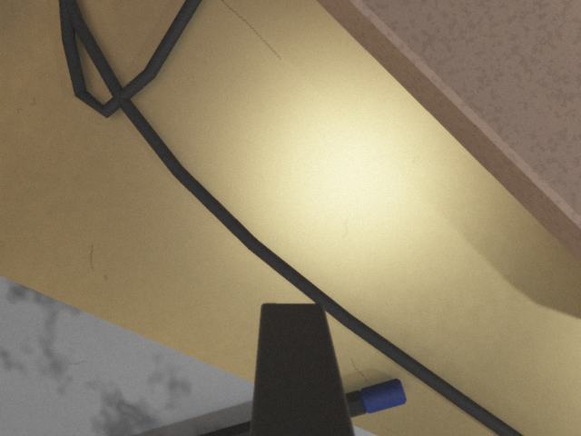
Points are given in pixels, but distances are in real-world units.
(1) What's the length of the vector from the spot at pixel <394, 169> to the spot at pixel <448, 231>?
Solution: approx. 0.026 m
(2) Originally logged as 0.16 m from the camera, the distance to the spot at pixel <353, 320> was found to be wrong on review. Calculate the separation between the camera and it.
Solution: approx. 0.172 m
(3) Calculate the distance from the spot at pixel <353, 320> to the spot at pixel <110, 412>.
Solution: approx. 0.093 m
